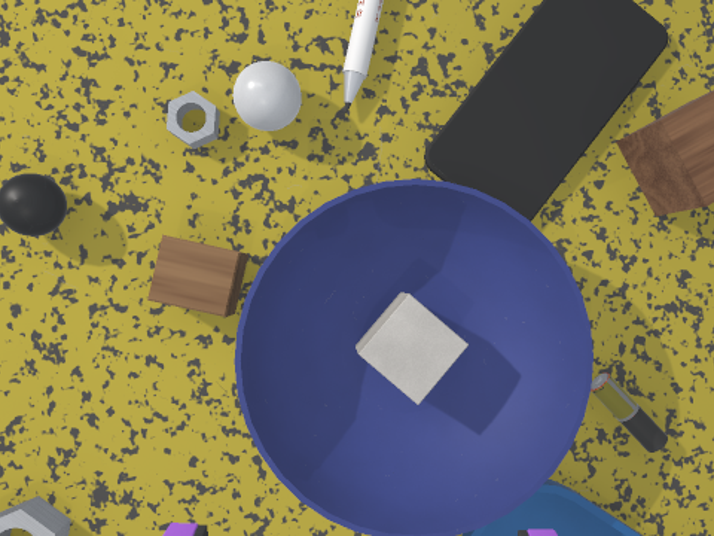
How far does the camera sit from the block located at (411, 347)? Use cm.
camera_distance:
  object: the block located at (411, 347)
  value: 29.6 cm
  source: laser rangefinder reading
29.6 cm
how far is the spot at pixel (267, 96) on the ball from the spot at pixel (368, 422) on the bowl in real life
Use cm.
17.5 cm
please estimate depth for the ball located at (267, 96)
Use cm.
30.3 cm
